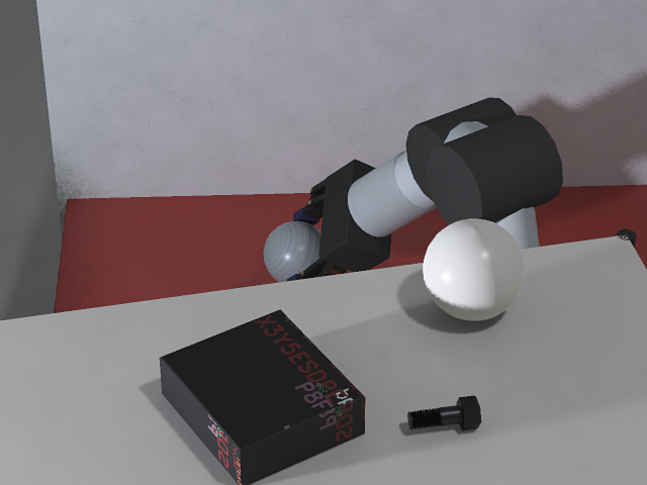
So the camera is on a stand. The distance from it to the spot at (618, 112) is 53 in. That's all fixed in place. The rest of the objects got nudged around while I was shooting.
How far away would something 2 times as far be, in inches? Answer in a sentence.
It works out to 106 in.
